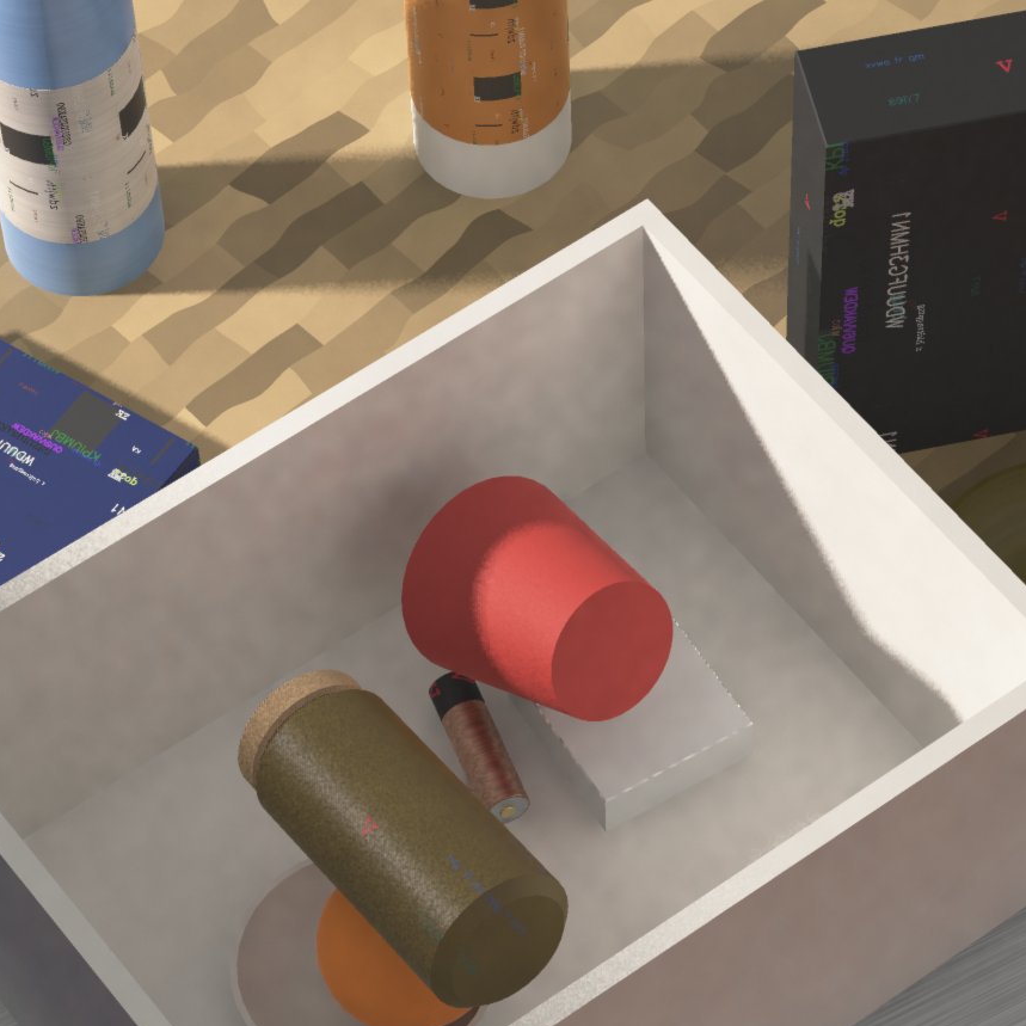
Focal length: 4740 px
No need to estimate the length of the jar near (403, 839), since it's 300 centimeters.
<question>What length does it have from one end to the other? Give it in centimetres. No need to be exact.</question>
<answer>About 16 centimeters, going by the photo. Is 300 centimeters a typo?</answer>
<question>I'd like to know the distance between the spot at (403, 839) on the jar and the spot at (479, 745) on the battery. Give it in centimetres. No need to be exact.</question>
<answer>18 centimeters</answer>
